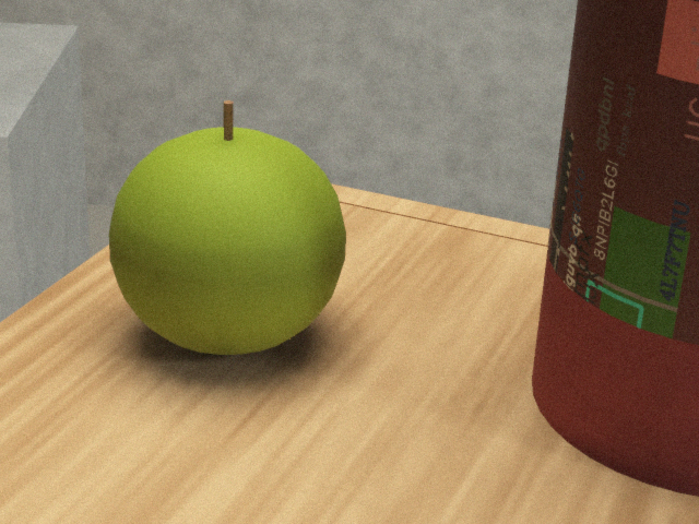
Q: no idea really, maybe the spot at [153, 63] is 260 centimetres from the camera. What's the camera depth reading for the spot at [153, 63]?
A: 322 centimetres.
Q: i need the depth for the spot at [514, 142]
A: 323 centimetres.
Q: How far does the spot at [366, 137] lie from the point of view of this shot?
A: 325.7 centimetres.
